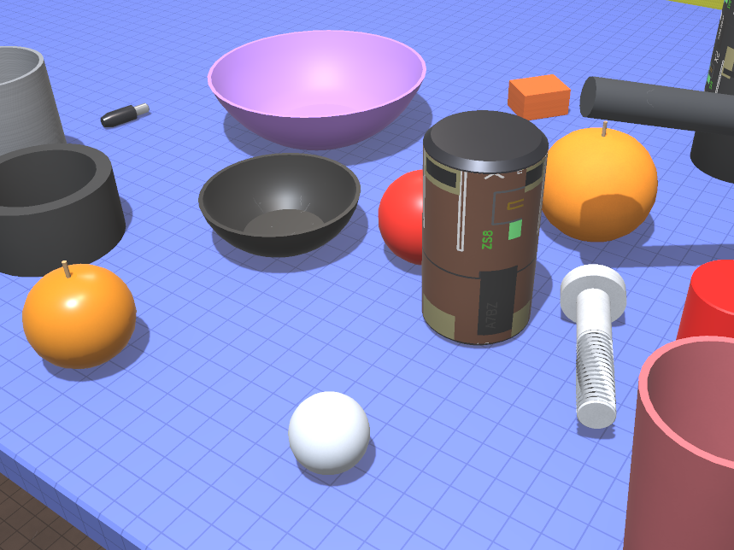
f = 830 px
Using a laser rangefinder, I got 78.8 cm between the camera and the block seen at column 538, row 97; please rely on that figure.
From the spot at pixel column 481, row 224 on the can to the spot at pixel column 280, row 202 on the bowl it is 24.2 cm.
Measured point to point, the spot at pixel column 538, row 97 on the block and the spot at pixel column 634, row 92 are 31.4 cm apart.
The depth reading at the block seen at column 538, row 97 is 78.8 cm.
